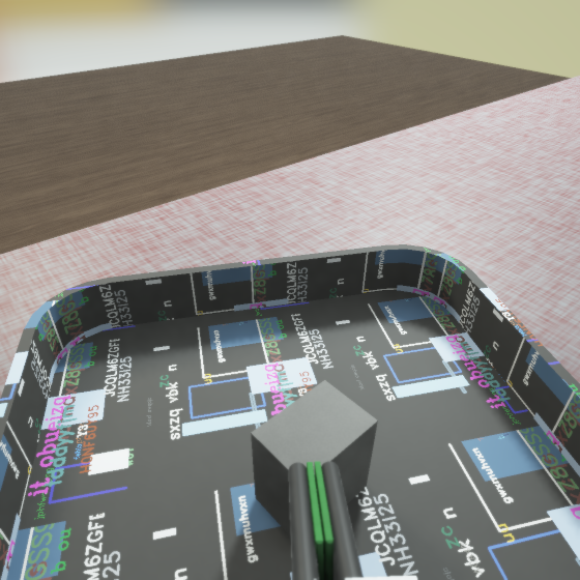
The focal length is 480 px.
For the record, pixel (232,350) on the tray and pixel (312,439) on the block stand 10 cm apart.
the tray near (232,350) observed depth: 24.9 cm.
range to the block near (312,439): 15.8 cm.
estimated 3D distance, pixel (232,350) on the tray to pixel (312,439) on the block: 10 cm.
